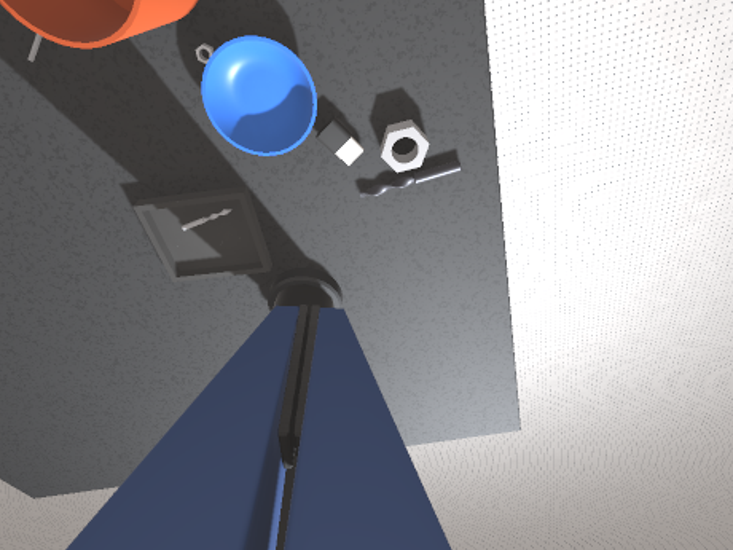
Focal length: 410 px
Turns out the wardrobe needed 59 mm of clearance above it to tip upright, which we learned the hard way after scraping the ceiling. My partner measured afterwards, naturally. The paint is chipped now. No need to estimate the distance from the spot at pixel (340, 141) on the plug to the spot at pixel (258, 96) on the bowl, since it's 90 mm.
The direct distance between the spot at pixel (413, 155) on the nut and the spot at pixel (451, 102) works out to 62 mm.
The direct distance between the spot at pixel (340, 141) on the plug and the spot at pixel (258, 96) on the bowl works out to 90 mm.
